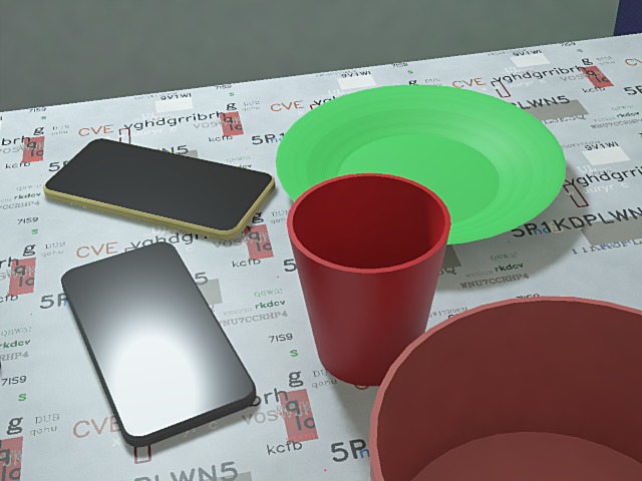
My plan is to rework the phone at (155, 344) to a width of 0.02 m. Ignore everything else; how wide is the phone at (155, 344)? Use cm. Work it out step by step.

Distance from the camera ≈ 54.4 cm
Endpoints: (94, 364), (214, 315)
Span in the image = √((214 - 94)² + (364 - 315)²) = 130 px
Focal length ≈ 930 px
Real span = distance from the camera × span in the image / focal length = 54.4 × 130 / 930 = 7.6 cm
